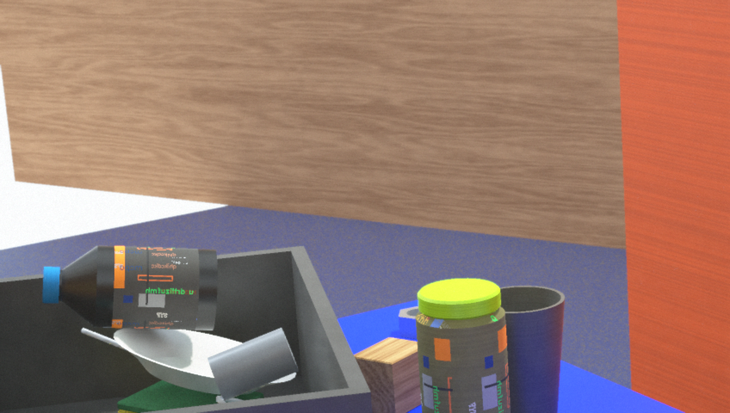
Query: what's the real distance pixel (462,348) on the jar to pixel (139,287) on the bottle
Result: approx. 0.9 feet
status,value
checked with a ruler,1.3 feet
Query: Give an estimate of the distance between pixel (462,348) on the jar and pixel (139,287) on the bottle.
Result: 1.3 feet
